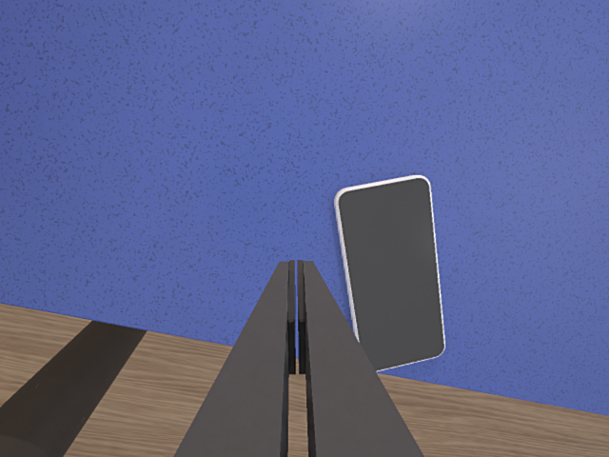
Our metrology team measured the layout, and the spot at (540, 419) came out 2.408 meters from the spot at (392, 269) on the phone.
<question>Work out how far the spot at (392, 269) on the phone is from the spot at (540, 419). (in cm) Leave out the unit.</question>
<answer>240.8</answer>
